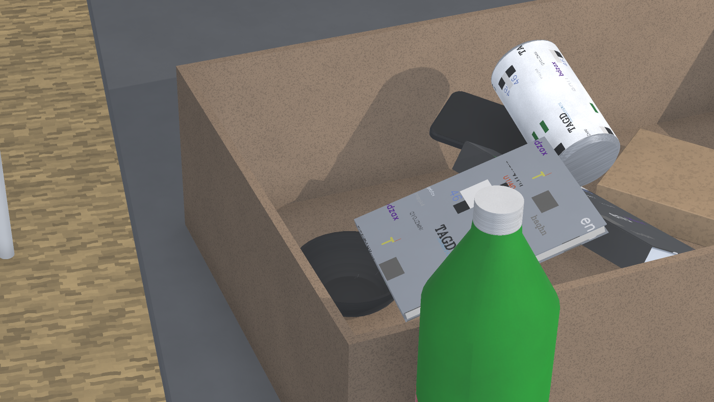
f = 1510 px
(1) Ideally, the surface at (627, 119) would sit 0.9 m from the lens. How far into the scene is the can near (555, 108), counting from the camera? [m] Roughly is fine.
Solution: 1.3 m.
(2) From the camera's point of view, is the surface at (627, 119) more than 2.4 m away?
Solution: No.
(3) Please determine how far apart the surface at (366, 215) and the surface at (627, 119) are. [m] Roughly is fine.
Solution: 0.4 m.
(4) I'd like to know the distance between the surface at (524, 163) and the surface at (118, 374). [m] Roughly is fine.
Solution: 1.4 m.
